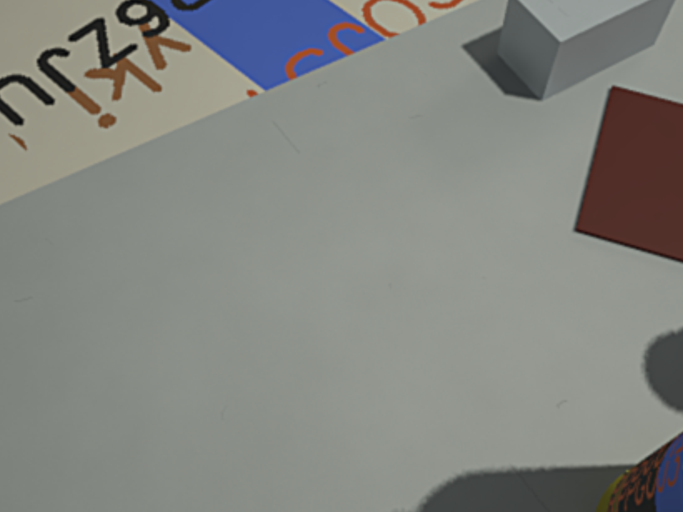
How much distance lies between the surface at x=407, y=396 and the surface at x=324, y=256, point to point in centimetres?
Roughly 6.4 centimeters.

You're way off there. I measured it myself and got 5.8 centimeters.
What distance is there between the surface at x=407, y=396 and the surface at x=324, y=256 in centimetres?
5.8 centimeters.

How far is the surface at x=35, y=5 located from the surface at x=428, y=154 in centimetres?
Roughly 18.1 centimeters.

